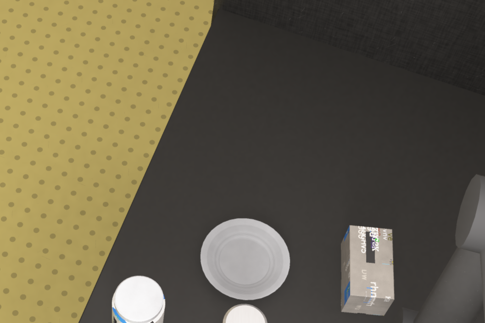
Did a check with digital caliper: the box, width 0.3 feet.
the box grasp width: 0.3 feet
